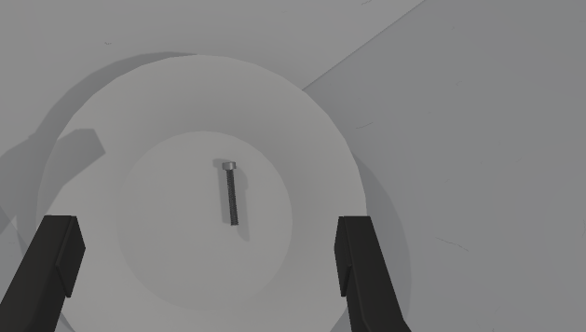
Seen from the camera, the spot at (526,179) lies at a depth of 245 mm.
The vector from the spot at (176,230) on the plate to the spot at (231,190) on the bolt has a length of 33 mm.
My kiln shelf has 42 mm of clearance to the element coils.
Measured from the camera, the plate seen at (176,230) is 248 mm away.
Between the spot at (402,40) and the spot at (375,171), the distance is 61 mm.
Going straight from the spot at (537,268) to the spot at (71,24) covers 243 mm.
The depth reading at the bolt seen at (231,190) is 242 mm.
